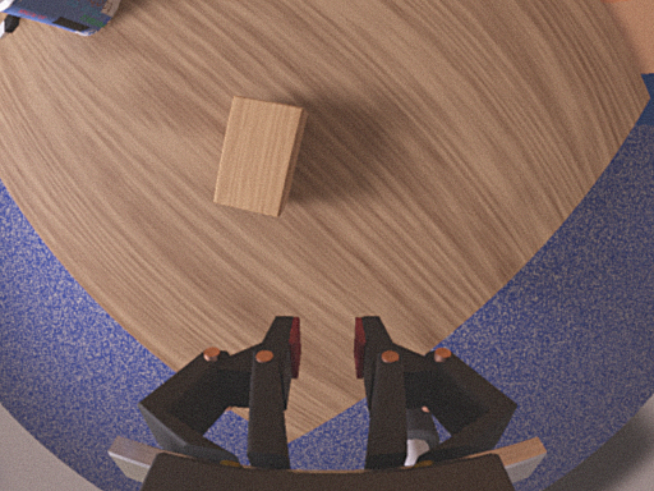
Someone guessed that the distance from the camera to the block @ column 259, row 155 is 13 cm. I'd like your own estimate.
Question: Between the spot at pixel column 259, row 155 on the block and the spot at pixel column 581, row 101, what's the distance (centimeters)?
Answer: 31.7 cm

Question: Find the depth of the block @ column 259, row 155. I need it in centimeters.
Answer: 19.1 cm

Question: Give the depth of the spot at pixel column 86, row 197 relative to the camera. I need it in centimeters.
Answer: 24.2 cm

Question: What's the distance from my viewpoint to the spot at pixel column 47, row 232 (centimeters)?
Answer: 25.4 cm

